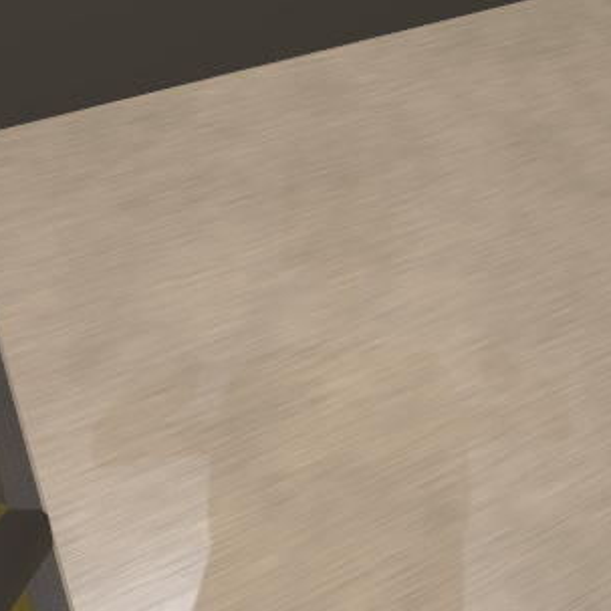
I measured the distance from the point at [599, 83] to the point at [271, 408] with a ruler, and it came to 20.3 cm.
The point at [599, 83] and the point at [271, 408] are 20.3 cm apart.
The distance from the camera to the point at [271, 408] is 19.9 cm.
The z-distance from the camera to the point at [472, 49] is 26.3 cm.
